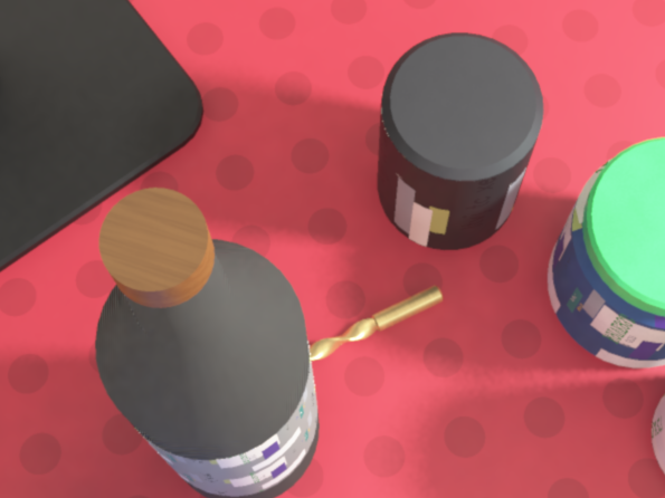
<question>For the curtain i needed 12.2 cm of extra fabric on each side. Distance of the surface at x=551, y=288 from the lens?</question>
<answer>~63.9 cm.</answer>
